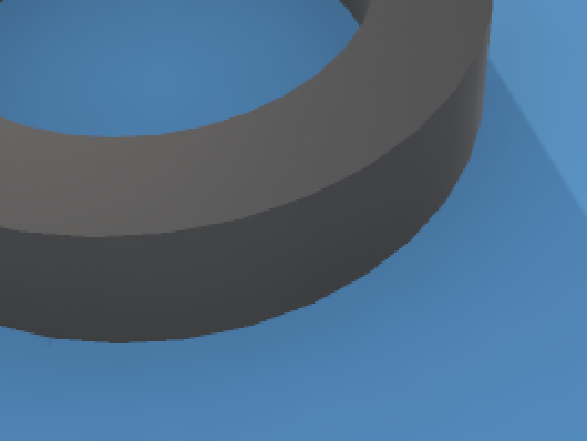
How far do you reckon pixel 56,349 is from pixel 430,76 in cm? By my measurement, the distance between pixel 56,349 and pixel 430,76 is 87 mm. I get 8.7 cm.
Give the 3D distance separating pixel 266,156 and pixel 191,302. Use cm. It comes to 3 cm.
